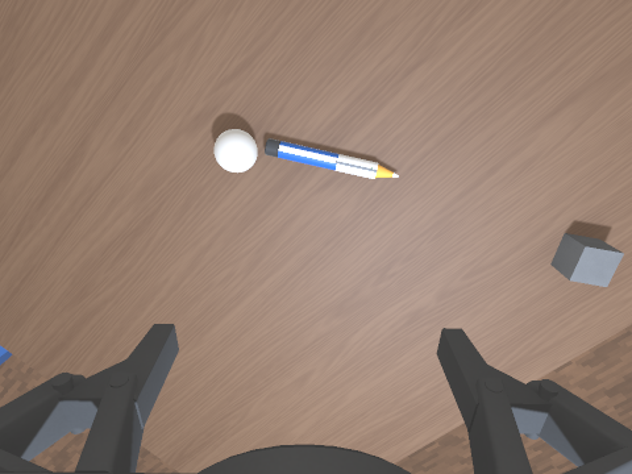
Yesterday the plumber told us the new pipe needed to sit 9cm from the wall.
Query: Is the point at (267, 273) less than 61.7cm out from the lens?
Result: Yep.
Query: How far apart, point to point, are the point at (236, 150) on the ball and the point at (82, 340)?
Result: 33.5cm.
